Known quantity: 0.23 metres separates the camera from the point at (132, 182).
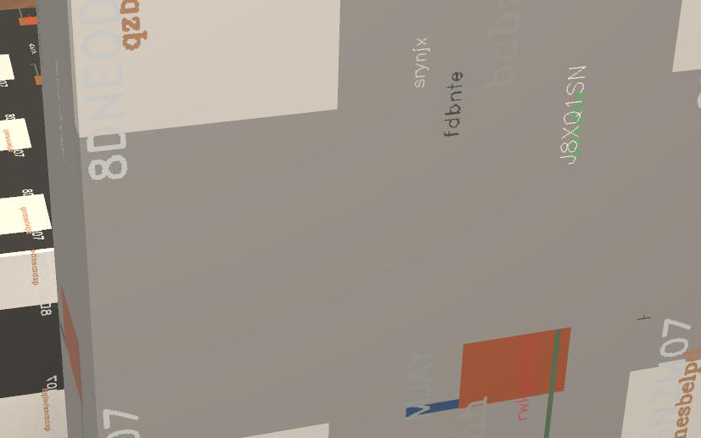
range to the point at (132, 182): 0.23 metres.
